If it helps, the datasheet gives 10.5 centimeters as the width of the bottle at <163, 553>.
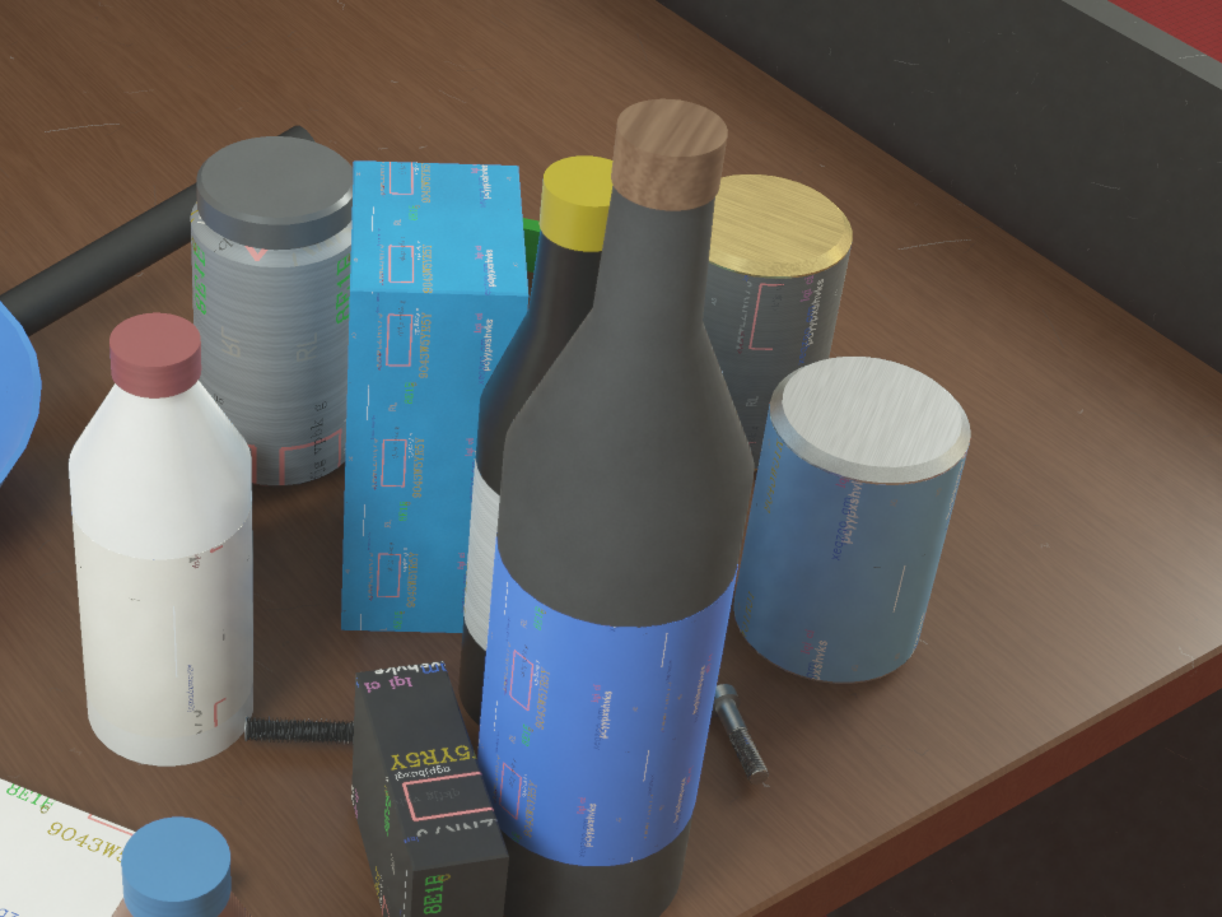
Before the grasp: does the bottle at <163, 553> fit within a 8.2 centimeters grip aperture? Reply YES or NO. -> NO
